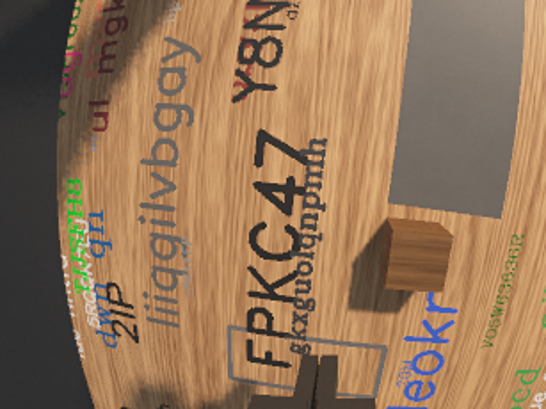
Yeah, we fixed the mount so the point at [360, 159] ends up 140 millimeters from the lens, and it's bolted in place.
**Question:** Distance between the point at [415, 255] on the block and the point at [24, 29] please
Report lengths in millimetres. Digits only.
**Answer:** 1213

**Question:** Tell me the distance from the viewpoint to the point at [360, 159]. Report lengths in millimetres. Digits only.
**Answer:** 140

